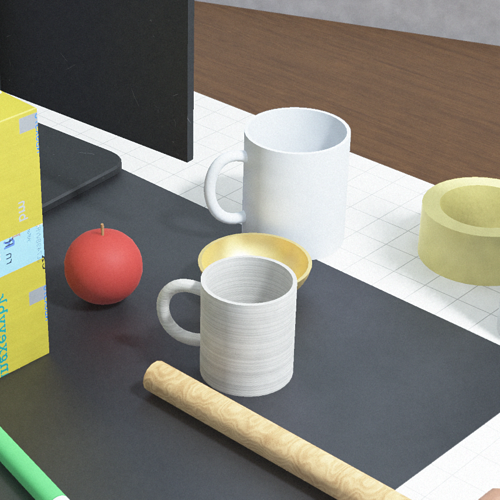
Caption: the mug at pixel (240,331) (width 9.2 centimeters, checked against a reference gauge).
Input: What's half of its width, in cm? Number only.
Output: 4.6
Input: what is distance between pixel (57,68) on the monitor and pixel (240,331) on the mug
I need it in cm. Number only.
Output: 30.3
